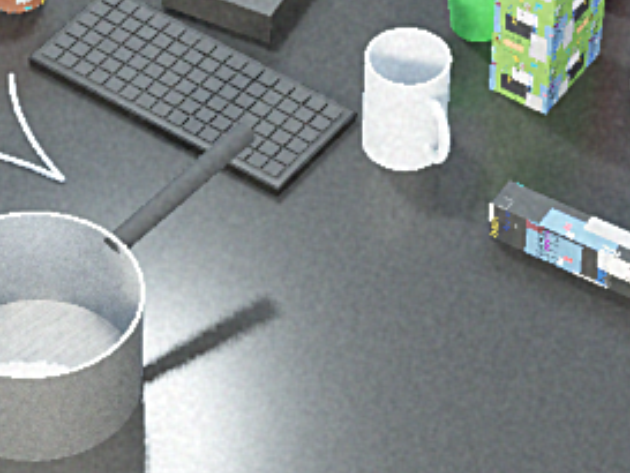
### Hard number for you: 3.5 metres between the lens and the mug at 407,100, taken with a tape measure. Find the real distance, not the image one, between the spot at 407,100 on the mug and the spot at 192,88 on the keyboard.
0.22 metres

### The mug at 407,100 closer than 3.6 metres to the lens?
Yes

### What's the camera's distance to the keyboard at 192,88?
3.61 metres

